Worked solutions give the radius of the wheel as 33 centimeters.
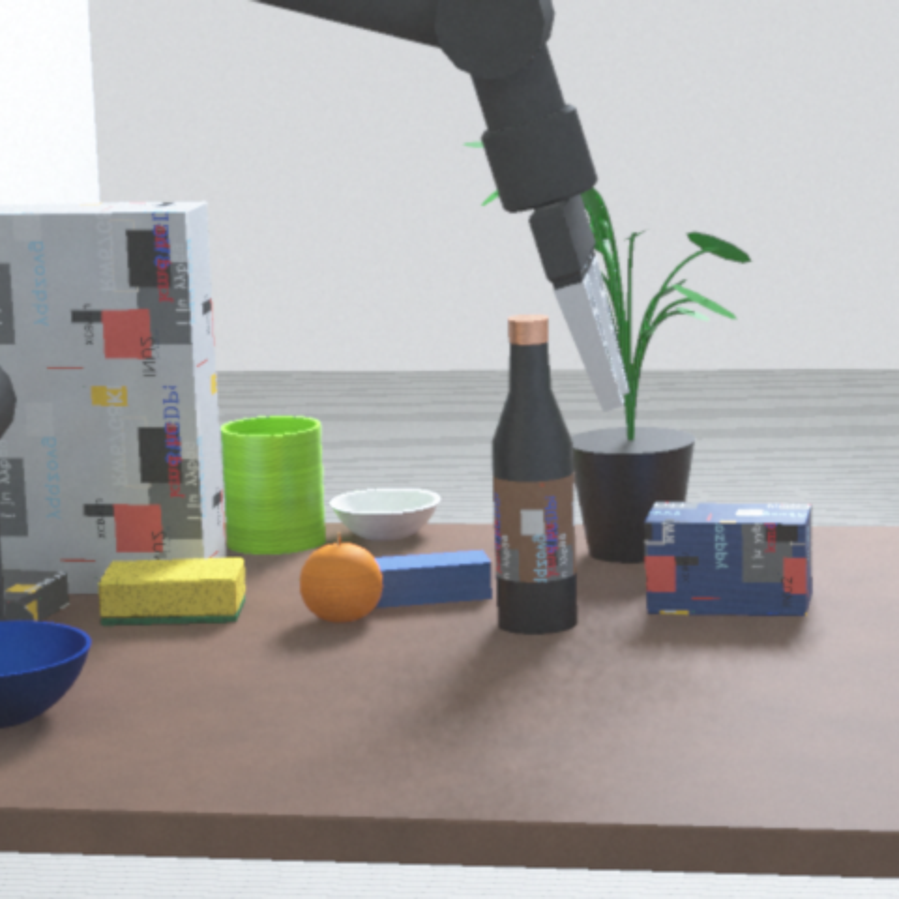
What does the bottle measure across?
6 centimeters.
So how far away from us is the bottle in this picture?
215 centimeters.
